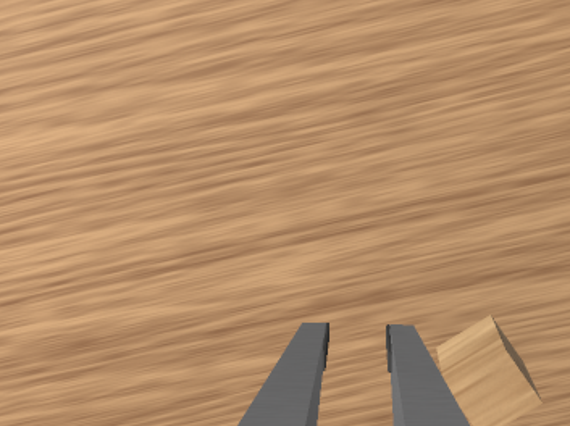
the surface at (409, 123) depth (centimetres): 17.4
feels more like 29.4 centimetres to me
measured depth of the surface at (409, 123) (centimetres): 17.4
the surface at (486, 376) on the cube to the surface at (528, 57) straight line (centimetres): 9.8
